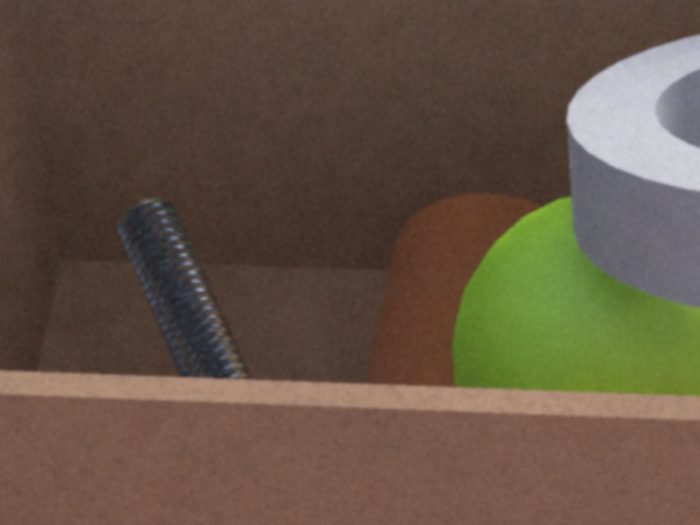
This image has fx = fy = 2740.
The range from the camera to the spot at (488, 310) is 57.6 cm.
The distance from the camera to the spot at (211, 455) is 50 cm.
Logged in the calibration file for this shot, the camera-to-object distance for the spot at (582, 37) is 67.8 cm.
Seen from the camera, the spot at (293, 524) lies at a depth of 51.3 cm.
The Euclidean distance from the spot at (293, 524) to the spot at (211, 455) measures 2.4 cm.
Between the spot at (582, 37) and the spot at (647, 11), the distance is 1.8 cm.
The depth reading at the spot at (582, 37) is 67.8 cm.
